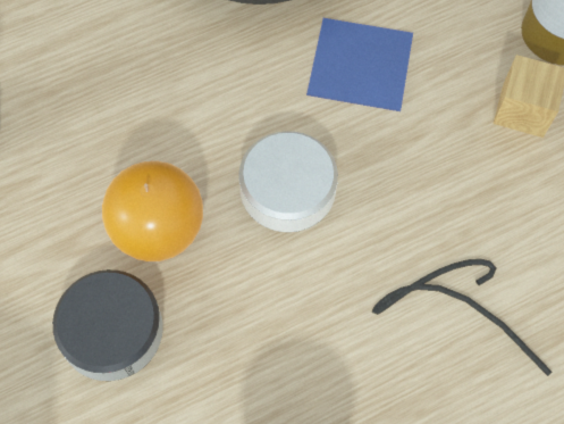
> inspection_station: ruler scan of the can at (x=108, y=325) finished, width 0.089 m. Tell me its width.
0.089 m
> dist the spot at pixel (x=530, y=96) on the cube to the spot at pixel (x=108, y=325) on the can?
about 0.434 m
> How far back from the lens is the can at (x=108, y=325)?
about 0.733 m
